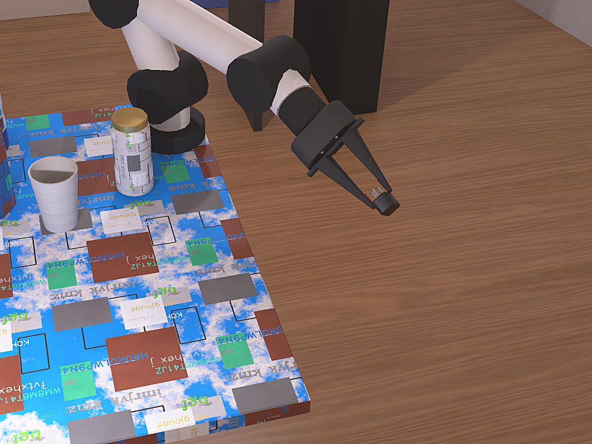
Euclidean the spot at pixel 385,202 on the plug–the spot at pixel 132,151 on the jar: 0.42 m
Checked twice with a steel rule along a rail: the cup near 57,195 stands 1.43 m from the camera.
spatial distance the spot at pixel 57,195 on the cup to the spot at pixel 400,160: 2.04 m
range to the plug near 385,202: 1.43 m
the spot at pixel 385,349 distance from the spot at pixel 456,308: 0.28 m
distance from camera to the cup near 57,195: 1.43 m
